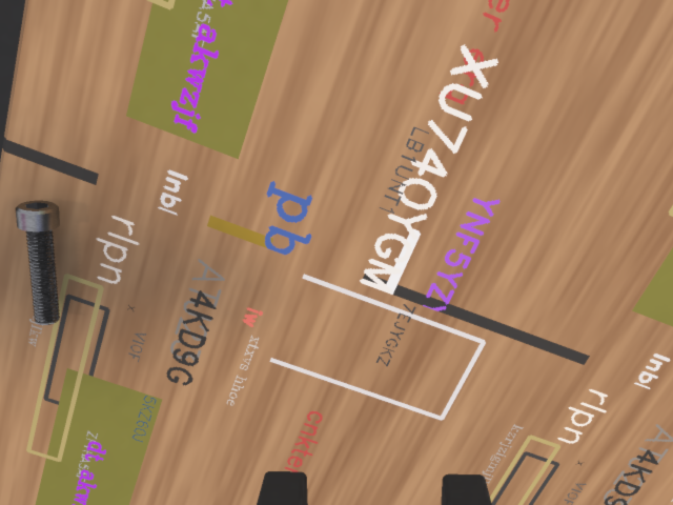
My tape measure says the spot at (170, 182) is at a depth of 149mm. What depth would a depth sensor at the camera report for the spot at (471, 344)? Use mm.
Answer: about 161mm
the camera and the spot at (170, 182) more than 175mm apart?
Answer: no
